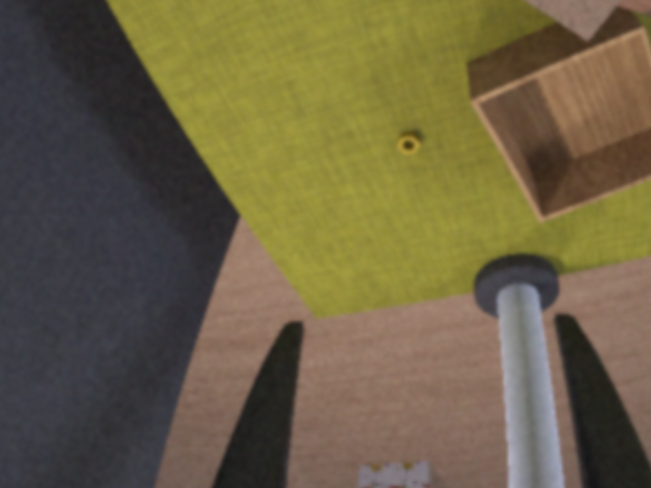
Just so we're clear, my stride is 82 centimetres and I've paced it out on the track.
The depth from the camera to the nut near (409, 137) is 40.6 centimetres.
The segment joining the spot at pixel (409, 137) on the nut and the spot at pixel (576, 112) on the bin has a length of 13.5 centimetres.
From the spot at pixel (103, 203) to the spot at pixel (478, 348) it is 181.4 centimetres.
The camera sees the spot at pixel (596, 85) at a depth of 34.6 centimetres.
